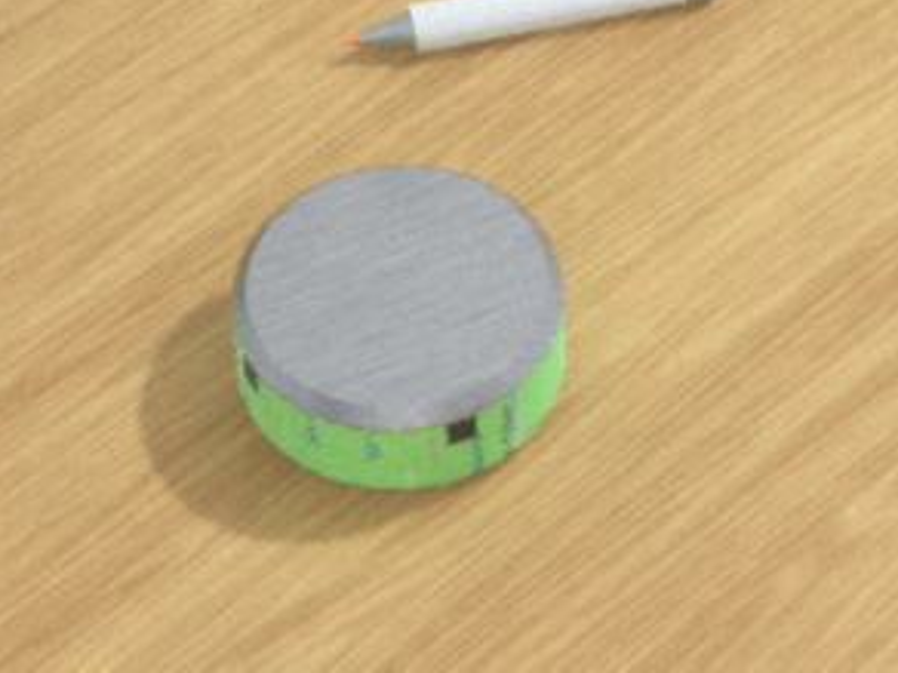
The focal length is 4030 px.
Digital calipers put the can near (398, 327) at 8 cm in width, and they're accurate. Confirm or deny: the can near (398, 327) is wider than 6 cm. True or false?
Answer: True
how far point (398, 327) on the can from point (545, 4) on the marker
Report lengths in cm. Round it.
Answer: Around 13 cm
